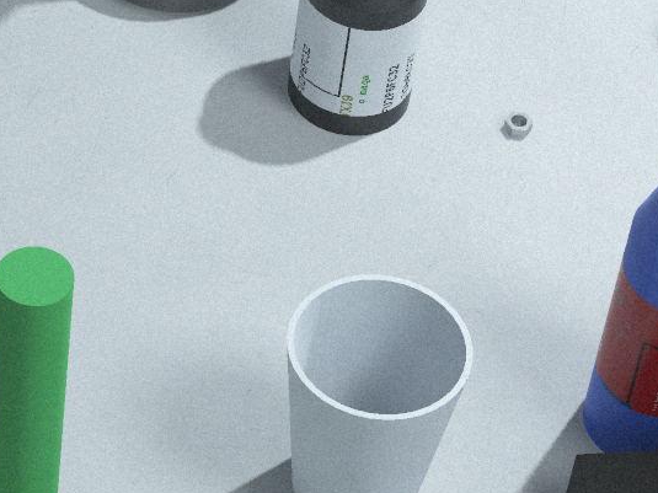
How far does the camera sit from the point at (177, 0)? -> 1.8 meters.
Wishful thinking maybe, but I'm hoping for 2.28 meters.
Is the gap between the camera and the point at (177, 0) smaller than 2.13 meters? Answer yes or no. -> Yes.
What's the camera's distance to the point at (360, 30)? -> 1.7 meters.
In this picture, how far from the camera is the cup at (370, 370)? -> 1.6 meters.
